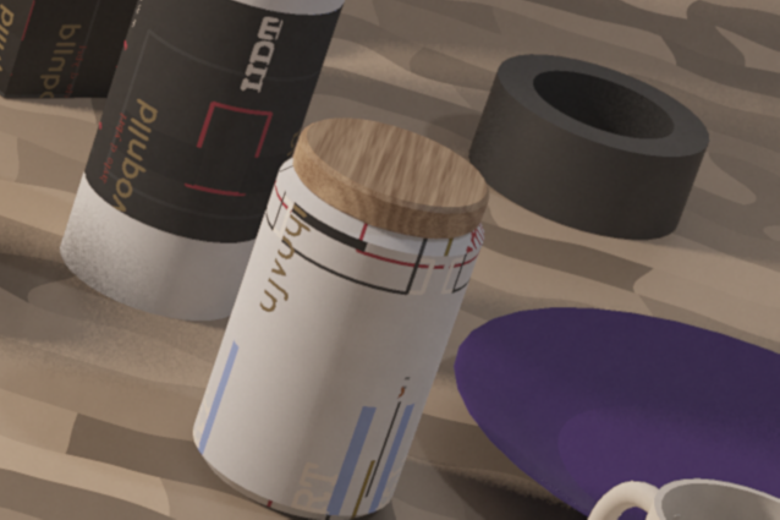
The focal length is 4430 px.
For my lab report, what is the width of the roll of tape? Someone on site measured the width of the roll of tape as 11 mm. Roughly 11 cm. The 11 mm figure must have the wrong number or unit.
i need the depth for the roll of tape about 222 cm
